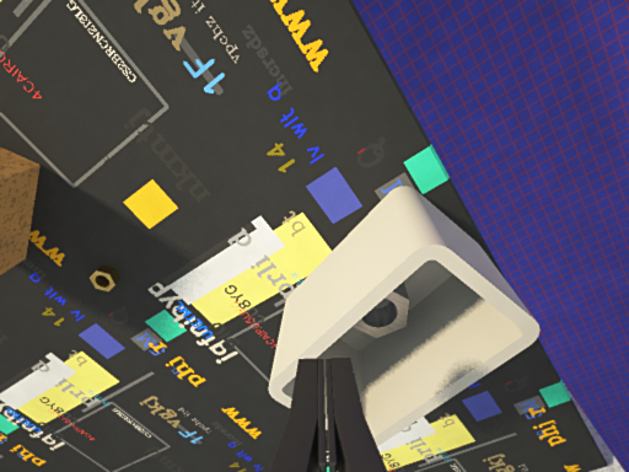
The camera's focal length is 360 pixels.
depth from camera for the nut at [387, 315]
Roughly 10.1 inches.

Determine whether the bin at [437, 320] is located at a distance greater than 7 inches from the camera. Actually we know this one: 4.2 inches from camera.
No.

